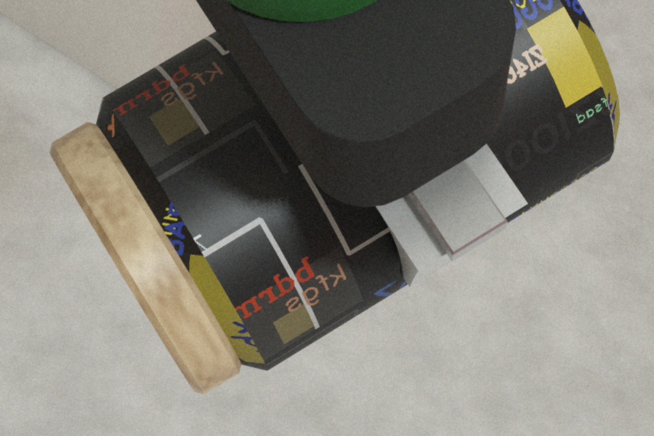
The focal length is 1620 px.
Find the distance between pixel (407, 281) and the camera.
Roughly 42.4 centimeters
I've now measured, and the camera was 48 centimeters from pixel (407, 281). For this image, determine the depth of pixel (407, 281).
48 centimeters
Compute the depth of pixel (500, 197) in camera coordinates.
Roughly 39.6 centimeters
